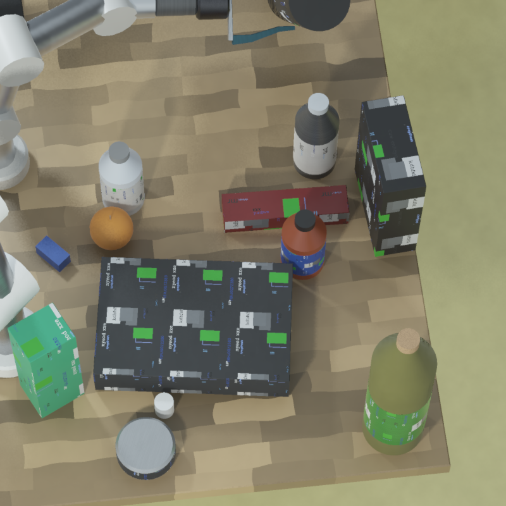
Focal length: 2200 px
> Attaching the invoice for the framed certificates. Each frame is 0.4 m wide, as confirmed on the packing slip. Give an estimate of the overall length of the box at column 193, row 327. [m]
around 0.3 m
